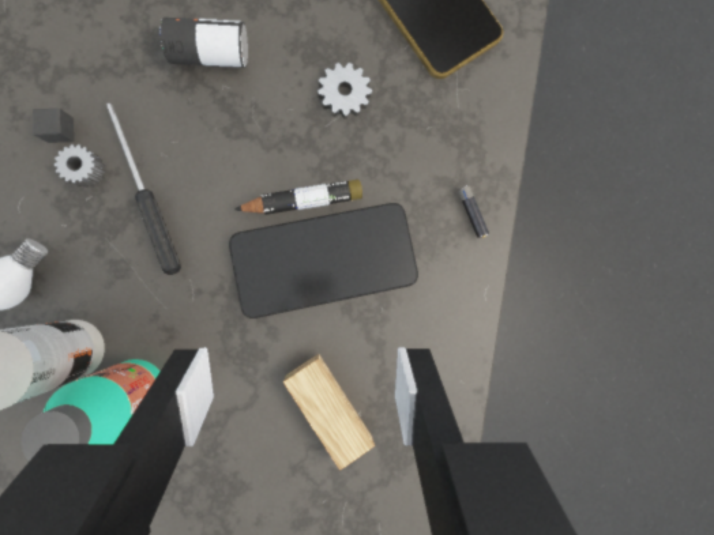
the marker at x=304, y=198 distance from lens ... 33 centimetres
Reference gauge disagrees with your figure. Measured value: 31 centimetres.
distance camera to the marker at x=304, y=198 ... 31 centimetres
